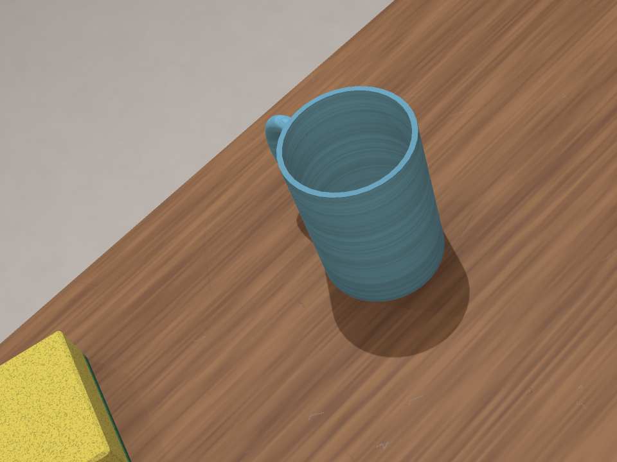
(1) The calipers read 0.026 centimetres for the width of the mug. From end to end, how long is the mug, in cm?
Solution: 12.3 centimetres.
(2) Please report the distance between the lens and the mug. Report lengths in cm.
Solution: 44 centimetres.
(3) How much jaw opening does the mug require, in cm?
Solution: Roughly 7 centimetres. The 0.026 centimetres figure must have the wrong number or unit.
